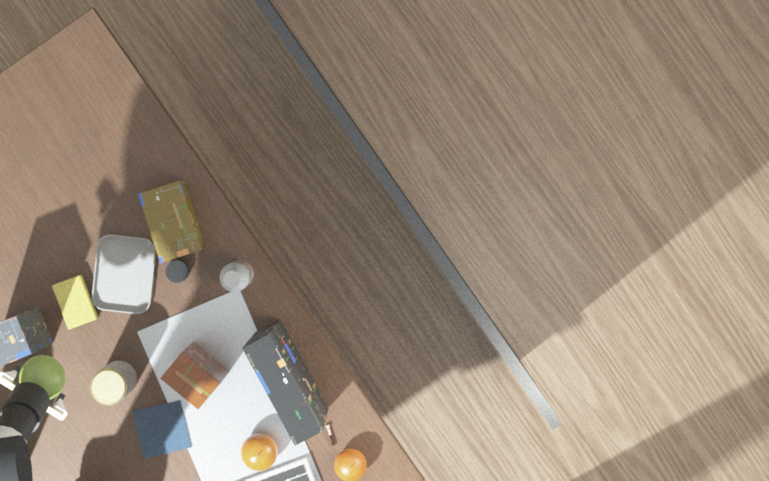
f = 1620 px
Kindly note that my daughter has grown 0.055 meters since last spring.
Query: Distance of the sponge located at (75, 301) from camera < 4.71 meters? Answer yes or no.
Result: Yes
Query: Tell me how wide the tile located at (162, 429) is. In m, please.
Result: 0.09 meters wide.
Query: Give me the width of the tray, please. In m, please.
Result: I'd estimate 0.11 meters.
